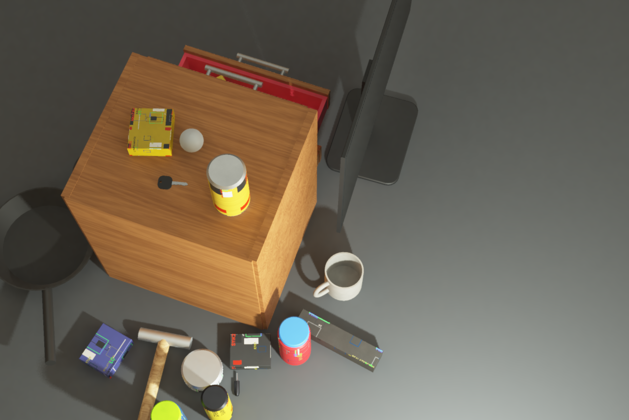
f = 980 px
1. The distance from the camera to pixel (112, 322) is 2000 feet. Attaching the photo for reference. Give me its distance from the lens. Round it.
Roughly 7 feet. The 2000 feet figure must have the wrong number or unit.
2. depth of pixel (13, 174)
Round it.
Around 7 feet.
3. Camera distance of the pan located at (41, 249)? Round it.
The pan located at (41, 249) sits about 7 feet away.
